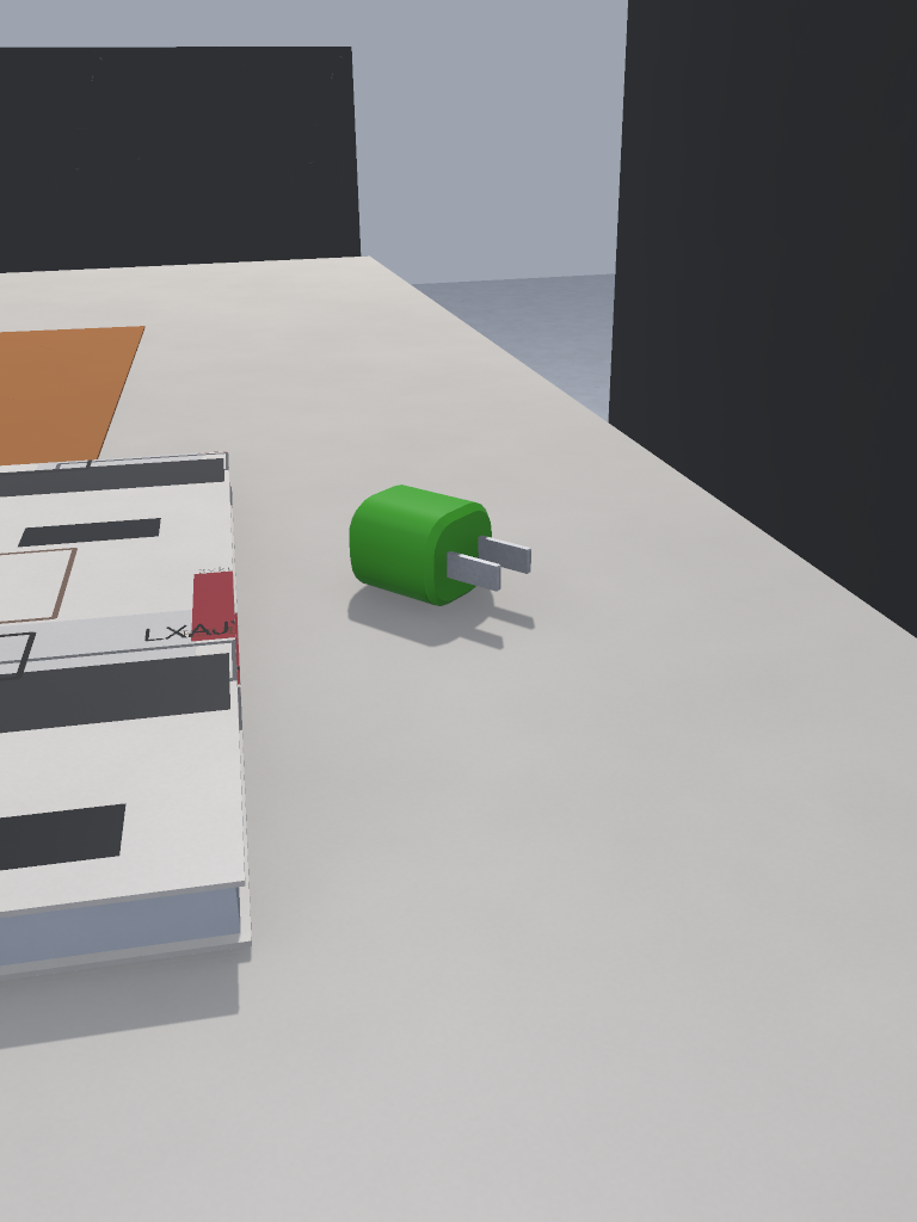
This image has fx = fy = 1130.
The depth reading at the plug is 26.4 cm.
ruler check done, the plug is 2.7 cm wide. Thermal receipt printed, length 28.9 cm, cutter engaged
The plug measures 2.7 cm across.
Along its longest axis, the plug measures 4.6 cm.
